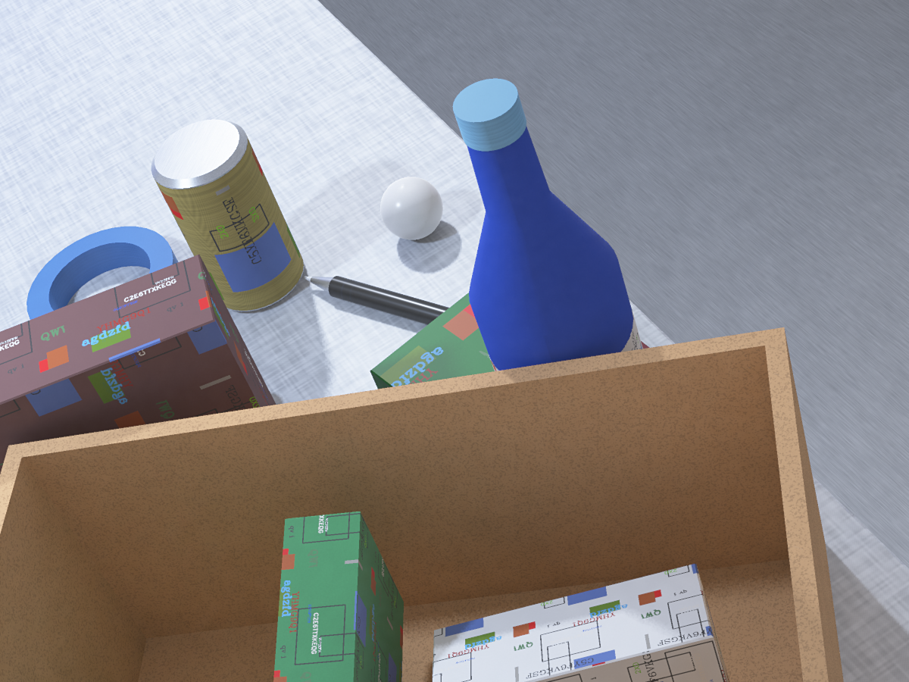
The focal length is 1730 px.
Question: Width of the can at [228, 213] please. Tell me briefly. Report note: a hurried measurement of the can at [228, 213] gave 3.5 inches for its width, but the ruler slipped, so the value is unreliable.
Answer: Approximately 2.5 inches.

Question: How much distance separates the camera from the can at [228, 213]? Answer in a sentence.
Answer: That's 43.9 inches.

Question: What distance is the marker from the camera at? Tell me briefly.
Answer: 44.7 inches.

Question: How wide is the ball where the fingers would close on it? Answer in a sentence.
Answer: My estimate is 1.6 inches.

